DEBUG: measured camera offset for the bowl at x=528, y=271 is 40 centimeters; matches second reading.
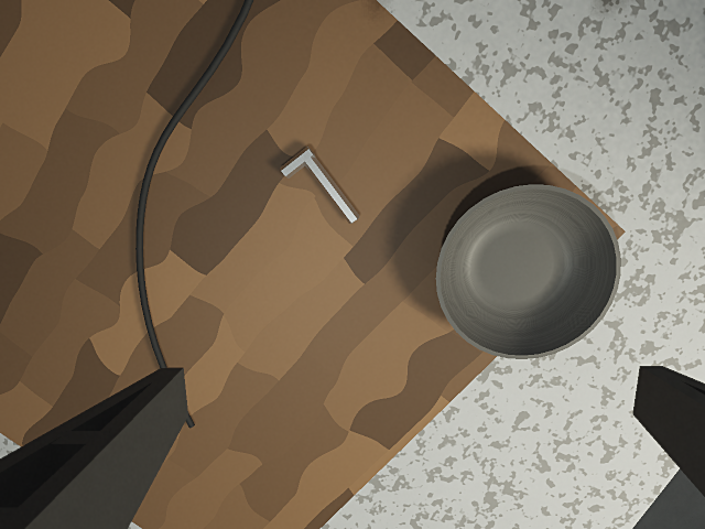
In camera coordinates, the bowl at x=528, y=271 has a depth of 40 centimeters.
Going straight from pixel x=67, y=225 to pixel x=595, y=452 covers 51.7 centimeters.
